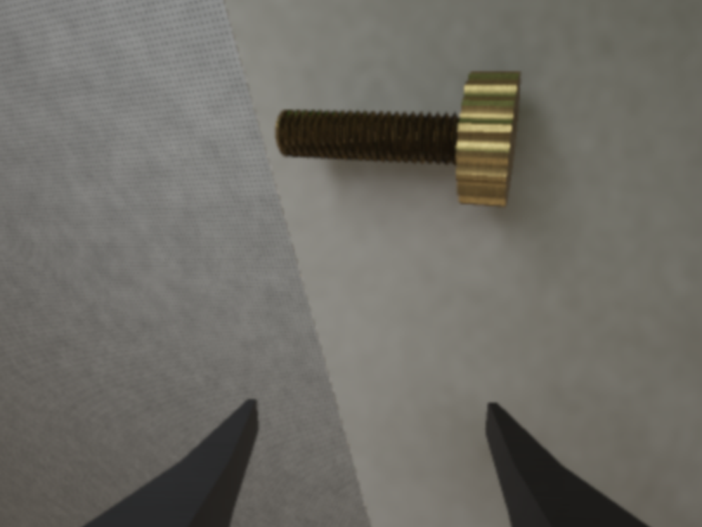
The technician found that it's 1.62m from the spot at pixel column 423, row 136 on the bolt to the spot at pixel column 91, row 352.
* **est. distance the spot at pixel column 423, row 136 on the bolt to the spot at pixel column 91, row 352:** 1.62m
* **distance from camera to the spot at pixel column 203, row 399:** 1.49m
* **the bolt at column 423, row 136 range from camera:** 0.18m
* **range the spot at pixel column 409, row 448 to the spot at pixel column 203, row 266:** 0.97m
